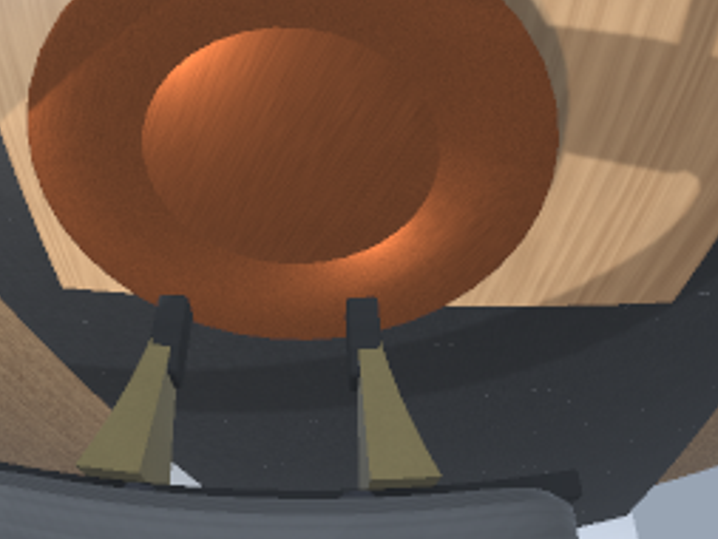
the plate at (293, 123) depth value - 22.3 centimeters
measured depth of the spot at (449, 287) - 28.8 centimeters
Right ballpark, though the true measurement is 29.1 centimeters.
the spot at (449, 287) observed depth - 29.1 centimeters
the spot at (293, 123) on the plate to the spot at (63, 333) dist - 24.7 centimeters
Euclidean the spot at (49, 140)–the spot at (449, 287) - 20.7 centimeters
